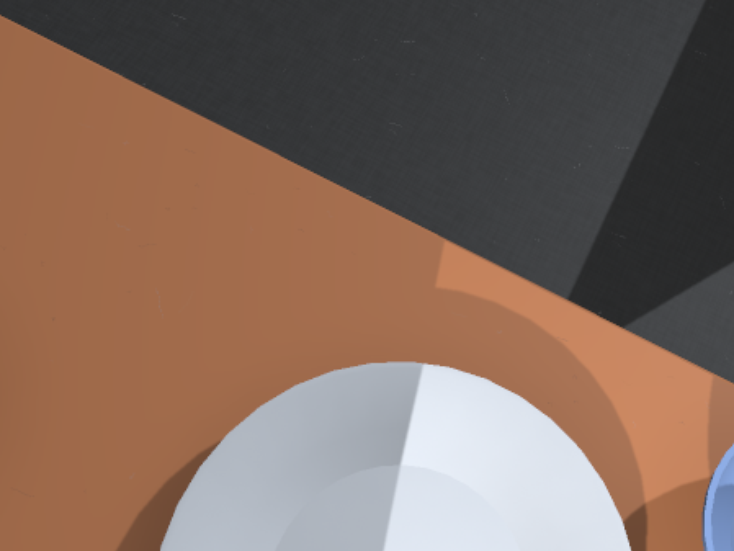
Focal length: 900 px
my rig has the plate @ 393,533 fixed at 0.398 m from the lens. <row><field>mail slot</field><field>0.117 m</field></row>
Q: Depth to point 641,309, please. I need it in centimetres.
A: 131.6 cm
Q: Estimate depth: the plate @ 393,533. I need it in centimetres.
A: 39.8 cm
